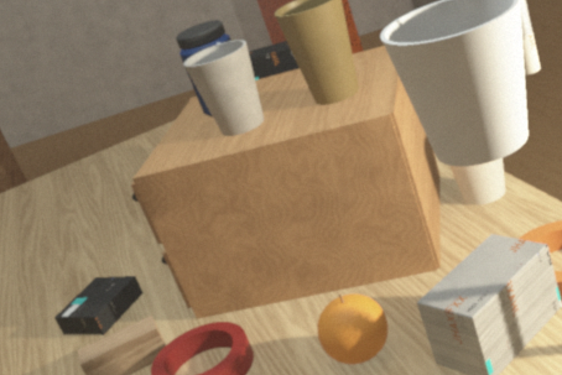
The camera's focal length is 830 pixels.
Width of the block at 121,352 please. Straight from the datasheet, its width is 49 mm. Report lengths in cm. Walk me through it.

True size = 4.9 cm (your figure)
So the width is 4.9 cm.
